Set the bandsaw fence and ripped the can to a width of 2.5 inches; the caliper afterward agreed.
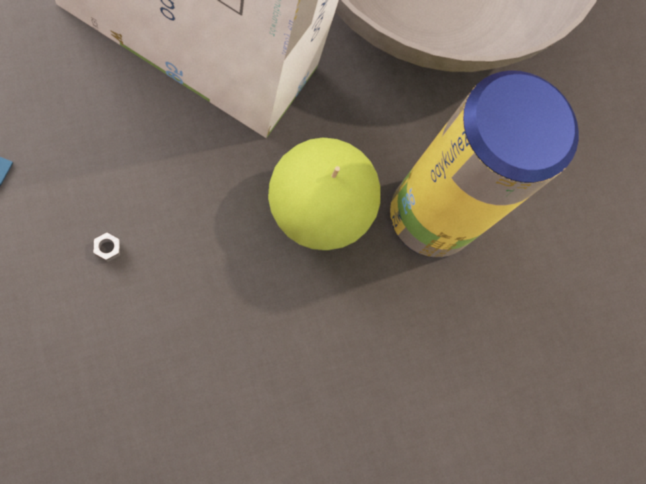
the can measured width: 2.5 inches
